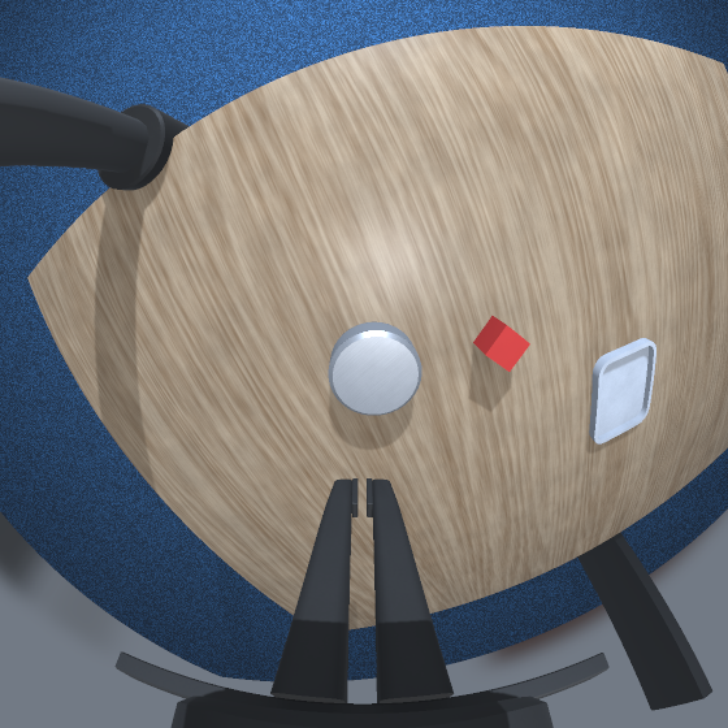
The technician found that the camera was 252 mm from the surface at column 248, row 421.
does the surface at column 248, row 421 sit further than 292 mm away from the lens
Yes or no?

no

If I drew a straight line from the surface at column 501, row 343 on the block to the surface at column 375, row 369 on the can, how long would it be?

about 87 mm

